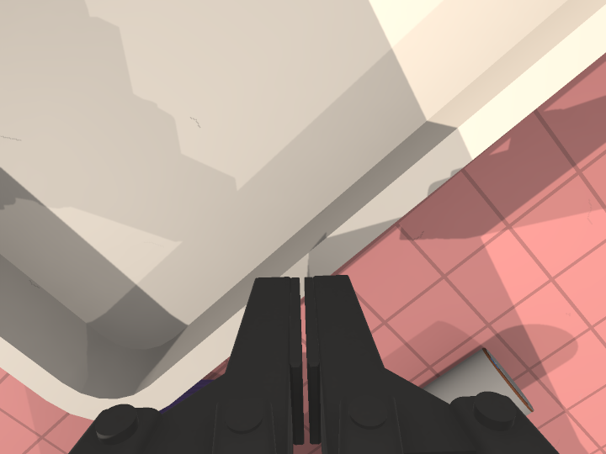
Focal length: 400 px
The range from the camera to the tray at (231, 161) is 10.8 cm.
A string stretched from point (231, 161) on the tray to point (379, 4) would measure 5.3 cm.
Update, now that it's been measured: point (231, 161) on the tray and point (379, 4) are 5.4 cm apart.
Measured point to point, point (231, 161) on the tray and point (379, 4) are 5.4 cm apart.
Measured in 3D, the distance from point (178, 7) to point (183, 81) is 1.7 cm.
